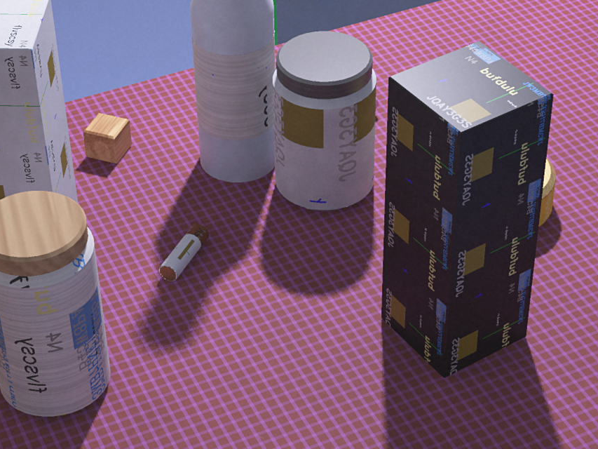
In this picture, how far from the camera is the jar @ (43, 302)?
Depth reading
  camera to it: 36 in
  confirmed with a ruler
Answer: 36 in
